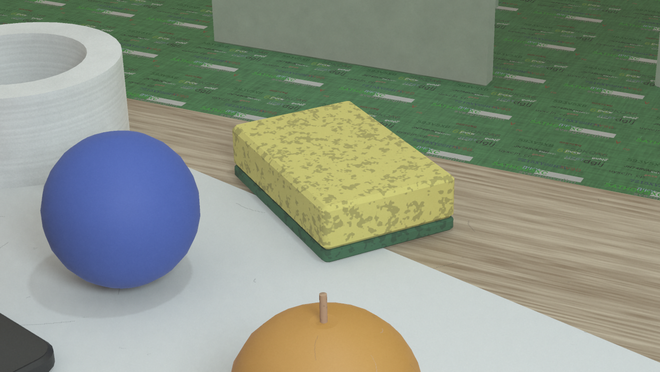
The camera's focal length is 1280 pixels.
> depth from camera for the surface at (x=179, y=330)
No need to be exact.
20 in
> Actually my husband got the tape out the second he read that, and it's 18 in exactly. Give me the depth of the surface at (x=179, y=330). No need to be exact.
18 in
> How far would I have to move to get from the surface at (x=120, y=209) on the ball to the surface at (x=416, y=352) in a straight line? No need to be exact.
5 in
